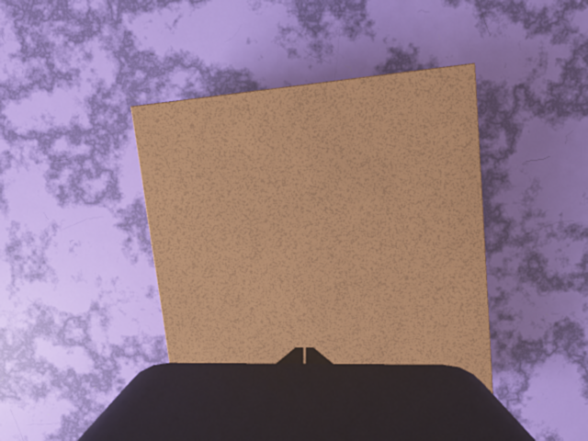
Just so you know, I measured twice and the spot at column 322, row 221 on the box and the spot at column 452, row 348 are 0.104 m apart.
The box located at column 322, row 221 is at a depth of 0.196 m.
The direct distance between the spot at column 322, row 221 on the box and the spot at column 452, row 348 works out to 0.104 m.
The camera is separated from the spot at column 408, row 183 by 0.192 m.
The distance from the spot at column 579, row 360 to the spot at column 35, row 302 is 0.395 m.
